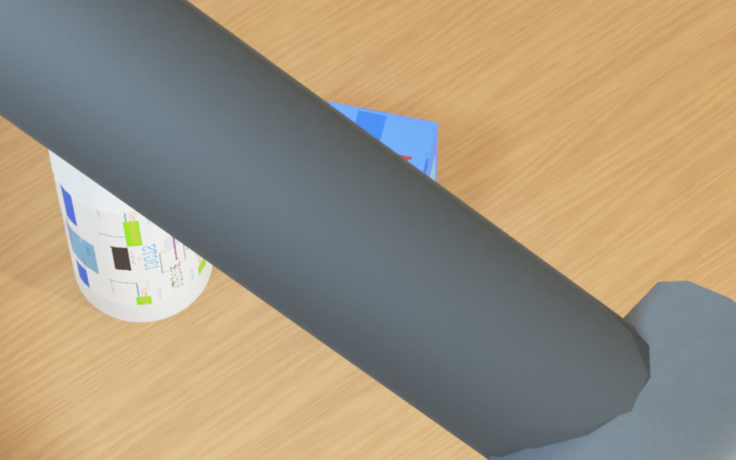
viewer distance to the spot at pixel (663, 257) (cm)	115.6
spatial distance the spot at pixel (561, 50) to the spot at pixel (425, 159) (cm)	15.3
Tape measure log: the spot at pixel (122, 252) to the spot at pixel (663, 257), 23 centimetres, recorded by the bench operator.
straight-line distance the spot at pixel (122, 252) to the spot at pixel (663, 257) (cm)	23
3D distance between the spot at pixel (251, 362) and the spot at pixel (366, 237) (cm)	48.5
